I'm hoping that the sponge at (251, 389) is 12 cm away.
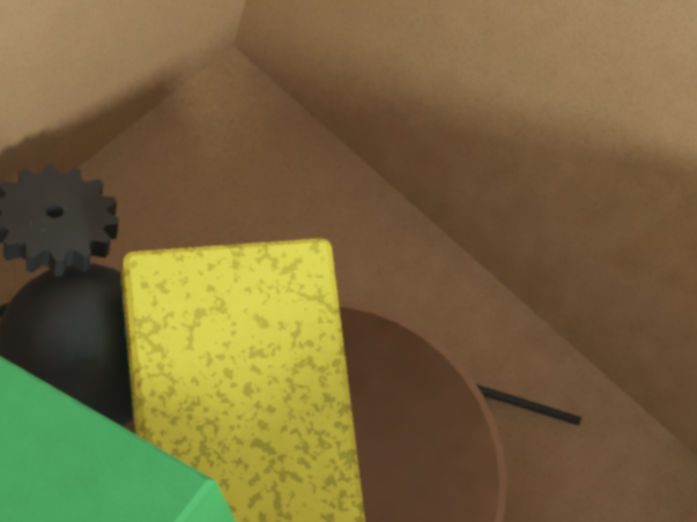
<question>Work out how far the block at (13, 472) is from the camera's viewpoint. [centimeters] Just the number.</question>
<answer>51.2</answer>
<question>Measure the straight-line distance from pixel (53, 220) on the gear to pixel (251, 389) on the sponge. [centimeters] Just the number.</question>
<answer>10.2</answer>
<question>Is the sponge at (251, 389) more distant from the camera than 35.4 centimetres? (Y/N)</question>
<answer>Y.</answer>
